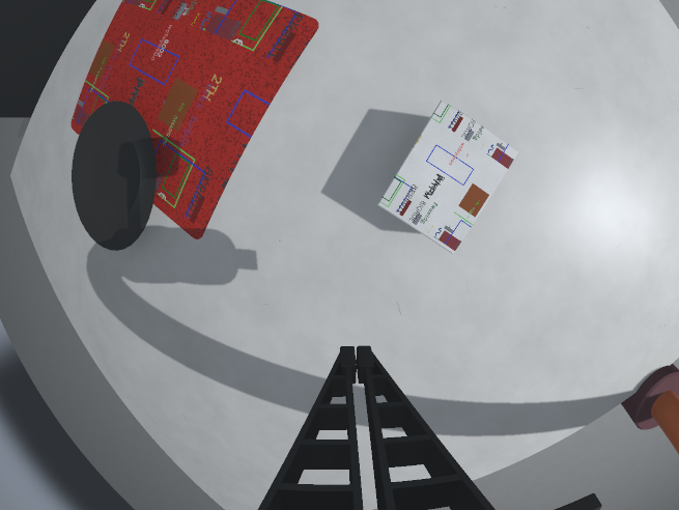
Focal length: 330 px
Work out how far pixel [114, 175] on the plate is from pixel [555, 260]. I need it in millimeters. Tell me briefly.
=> About 509 mm.
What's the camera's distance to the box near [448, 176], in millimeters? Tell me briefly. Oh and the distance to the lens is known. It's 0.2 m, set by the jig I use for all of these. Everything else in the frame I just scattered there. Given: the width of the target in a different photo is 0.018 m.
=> It's 200 mm, as stated.
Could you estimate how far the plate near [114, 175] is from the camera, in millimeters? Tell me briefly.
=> The camera is 345 mm from the plate near [114, 175].
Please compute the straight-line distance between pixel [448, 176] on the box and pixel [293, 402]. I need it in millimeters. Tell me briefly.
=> I get 306 mm.
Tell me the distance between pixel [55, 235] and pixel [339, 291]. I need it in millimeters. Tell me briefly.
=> I get 511 mm.
